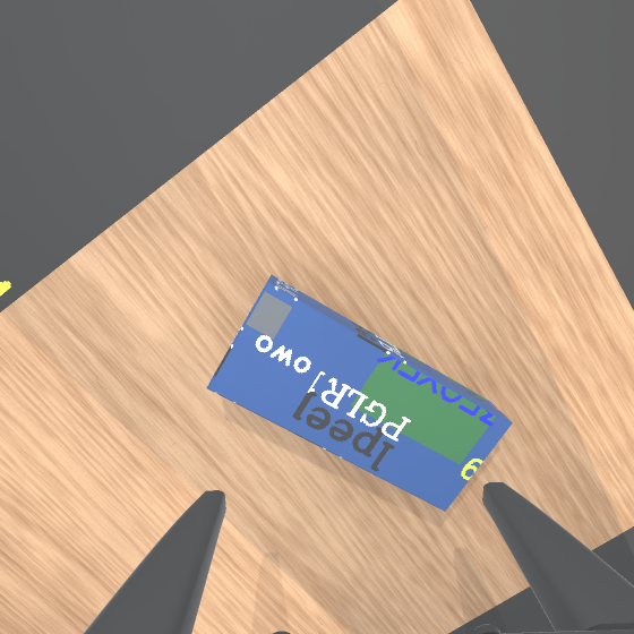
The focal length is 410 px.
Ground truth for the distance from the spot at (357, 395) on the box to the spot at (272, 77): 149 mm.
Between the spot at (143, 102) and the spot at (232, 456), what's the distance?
181 mm

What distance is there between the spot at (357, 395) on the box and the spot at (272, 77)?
149 mm

